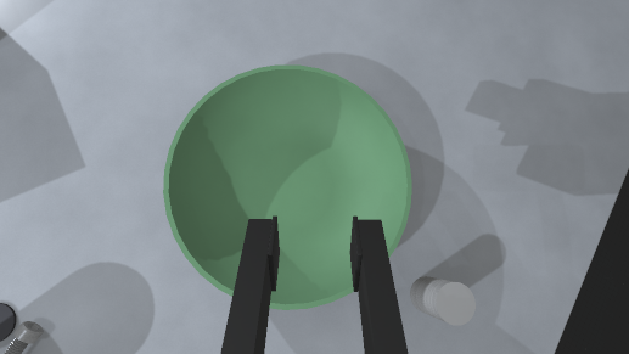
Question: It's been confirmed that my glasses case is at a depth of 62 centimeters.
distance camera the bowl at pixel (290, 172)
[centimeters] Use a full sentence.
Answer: Along the camera's viewing axis, the bowl at pixel (290, 172) is 25.6 centimeters out.

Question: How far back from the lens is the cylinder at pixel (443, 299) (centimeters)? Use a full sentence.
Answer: In camera coordinates, the cylinder at pixel (443, 299) has a depth of 21.4 centimeters.

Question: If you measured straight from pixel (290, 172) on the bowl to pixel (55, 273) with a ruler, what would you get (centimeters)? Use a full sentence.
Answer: The segment joining pixel (290, 172) on the bowl and pixel (55, 273) has a length of 15.7 centimeters.

